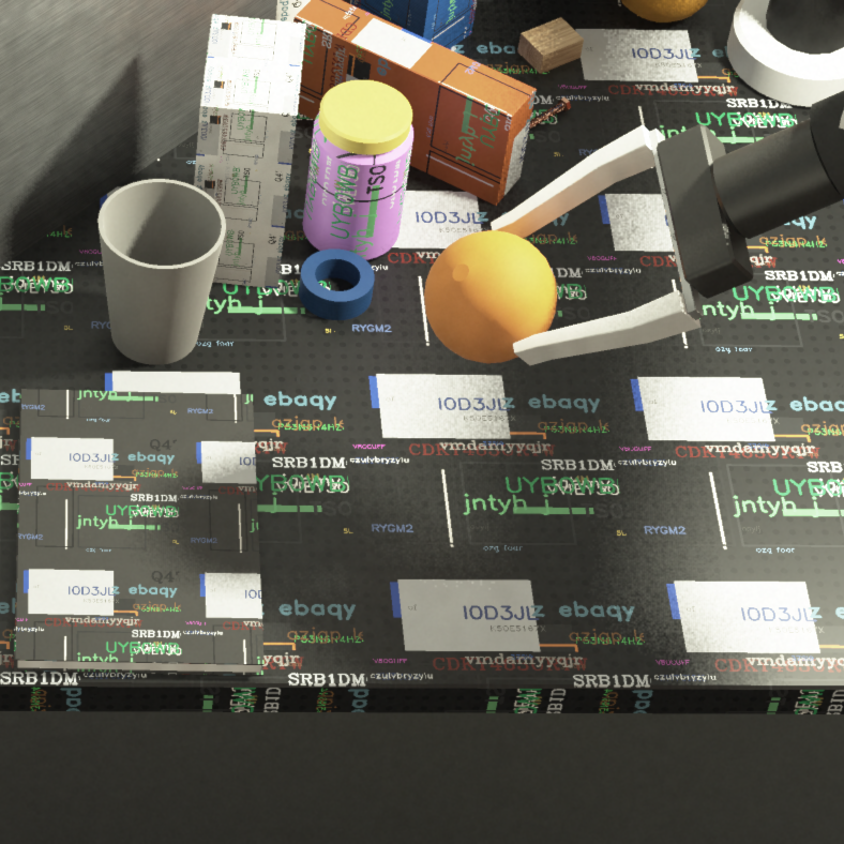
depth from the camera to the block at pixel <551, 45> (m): 2.41
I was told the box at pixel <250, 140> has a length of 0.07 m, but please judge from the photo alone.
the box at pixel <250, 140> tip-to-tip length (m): 0.19
